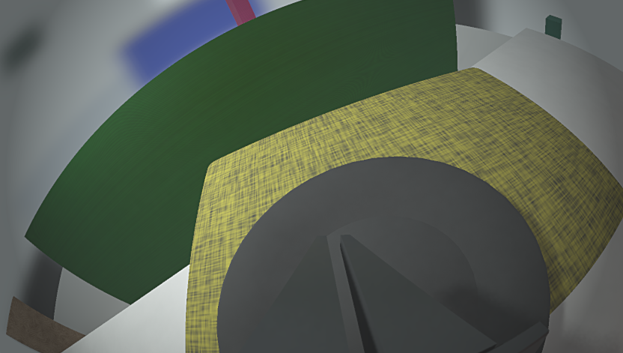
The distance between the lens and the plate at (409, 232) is 17.6 centimeters.
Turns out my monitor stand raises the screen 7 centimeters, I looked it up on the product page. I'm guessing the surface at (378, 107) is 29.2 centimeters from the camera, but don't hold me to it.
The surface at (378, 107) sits 32 centimeters from the camera.
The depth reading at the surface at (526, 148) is 17.9 centimeters.
